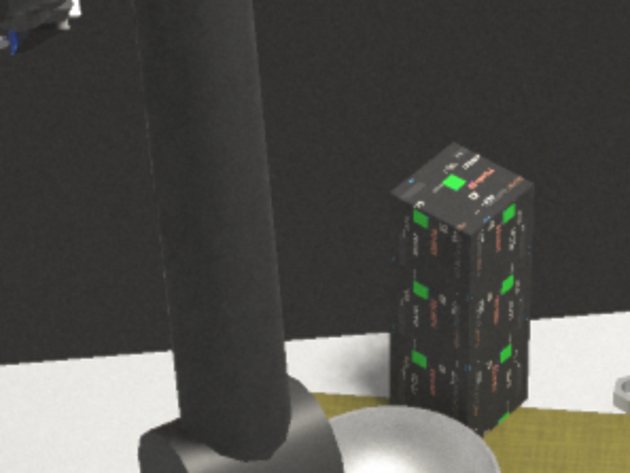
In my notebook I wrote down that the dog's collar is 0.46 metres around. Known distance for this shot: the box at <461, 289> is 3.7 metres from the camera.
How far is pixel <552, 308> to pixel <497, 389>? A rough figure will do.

roughly 1.4 metres

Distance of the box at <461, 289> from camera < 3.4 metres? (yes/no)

no

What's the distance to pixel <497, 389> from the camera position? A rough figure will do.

roughly 3.8 metres

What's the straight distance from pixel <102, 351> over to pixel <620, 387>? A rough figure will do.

roughly 1.3 metres

